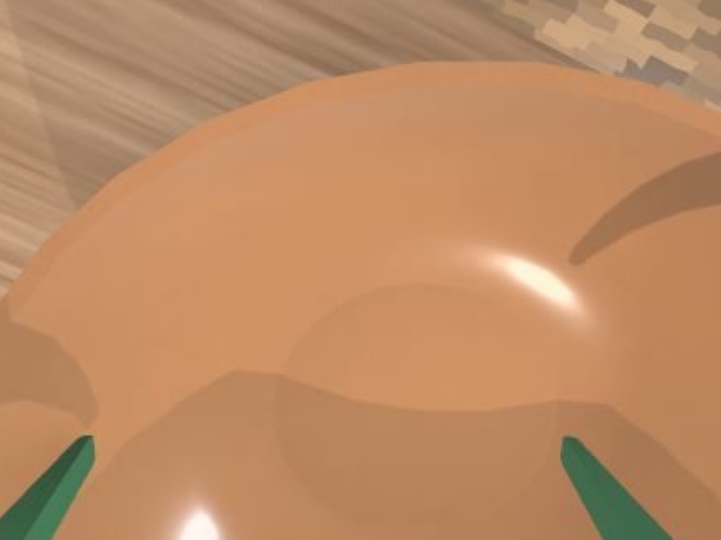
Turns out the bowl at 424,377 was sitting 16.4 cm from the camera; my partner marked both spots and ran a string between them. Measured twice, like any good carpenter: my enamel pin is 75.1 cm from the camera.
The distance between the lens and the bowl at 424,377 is 16.4 cm.
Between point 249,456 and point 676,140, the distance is 12.4 cm.
